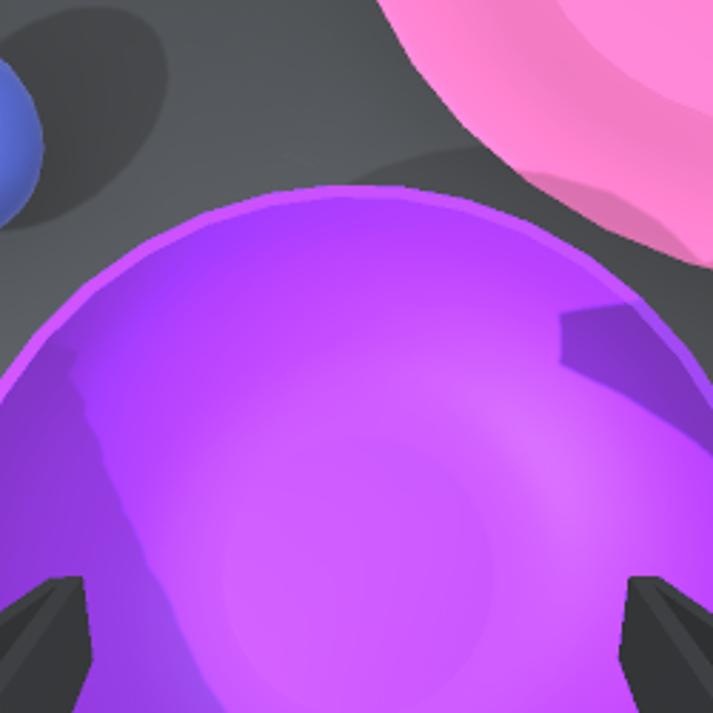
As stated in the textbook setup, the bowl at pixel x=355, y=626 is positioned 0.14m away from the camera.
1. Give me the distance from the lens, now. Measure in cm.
14 cm.
